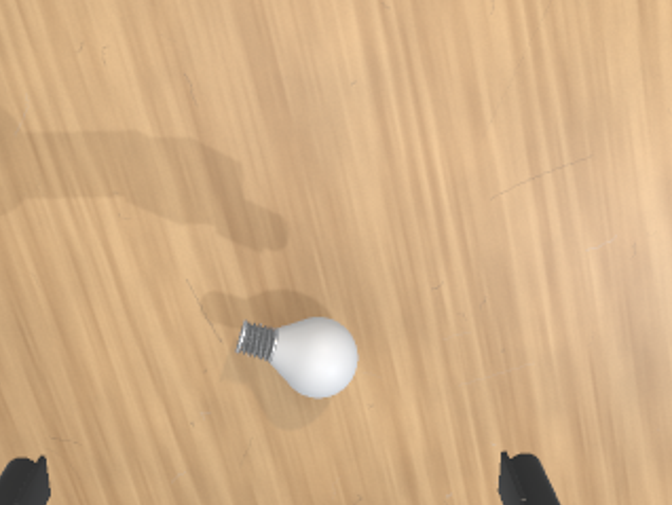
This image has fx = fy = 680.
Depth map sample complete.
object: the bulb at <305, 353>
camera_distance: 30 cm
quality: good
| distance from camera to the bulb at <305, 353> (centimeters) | 30 |
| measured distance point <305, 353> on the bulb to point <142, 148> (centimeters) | 11 |
